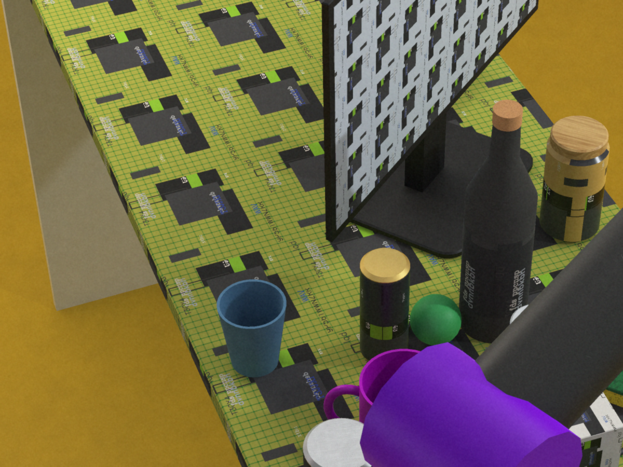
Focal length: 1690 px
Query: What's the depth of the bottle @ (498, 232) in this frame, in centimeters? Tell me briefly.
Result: 176 cm or so.
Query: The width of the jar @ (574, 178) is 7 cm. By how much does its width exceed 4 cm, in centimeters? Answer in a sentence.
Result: That comes to 3 cm.
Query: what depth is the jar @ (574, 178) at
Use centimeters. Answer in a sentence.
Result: It's 192 cm away.
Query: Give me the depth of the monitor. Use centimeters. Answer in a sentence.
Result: The camera is 188 cm from the monitor.
